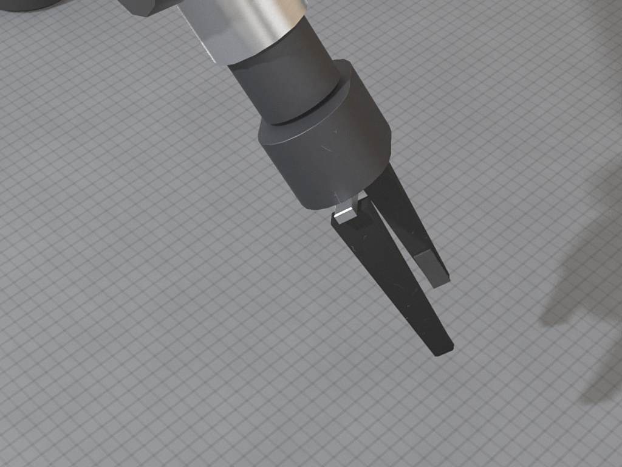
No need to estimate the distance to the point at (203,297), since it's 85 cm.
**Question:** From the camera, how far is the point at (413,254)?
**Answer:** roughly 75.2 cm

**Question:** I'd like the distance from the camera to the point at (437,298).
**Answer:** roughly 84.8 cm

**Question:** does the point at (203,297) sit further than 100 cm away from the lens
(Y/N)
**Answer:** N

